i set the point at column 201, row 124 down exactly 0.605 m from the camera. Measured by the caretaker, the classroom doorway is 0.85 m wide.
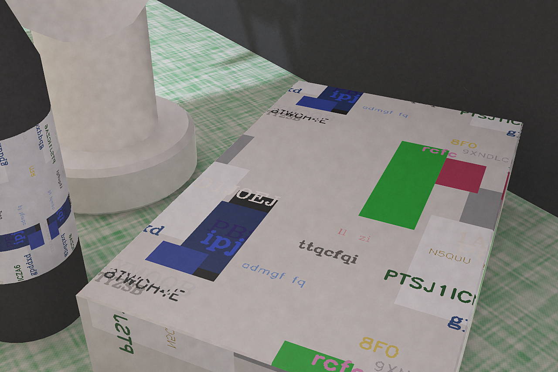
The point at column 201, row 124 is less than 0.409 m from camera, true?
No.

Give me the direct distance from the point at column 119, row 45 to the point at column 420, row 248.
0.255 m.

